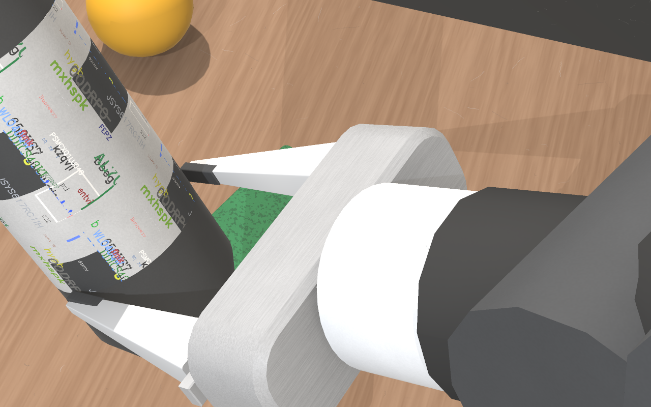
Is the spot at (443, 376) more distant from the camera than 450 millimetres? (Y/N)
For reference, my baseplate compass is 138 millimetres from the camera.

N

